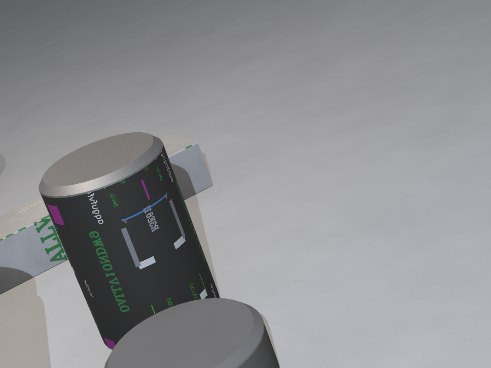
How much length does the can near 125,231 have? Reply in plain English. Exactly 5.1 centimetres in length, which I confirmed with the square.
5.1 centimetres end to end.
